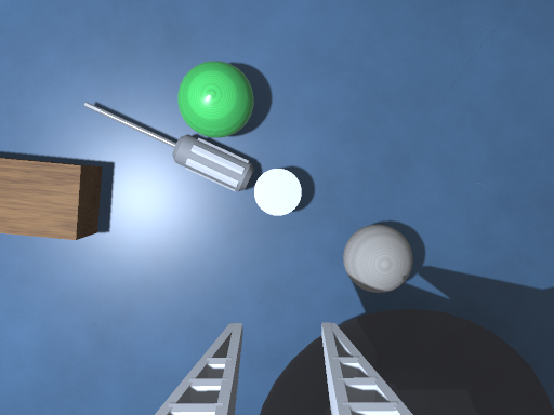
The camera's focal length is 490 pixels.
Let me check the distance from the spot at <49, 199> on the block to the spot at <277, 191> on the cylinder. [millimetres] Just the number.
126
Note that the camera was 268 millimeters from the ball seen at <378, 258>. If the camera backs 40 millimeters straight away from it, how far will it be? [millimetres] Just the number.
308
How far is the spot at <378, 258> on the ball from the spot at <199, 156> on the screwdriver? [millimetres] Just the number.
116
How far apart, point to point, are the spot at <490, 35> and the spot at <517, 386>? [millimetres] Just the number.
215
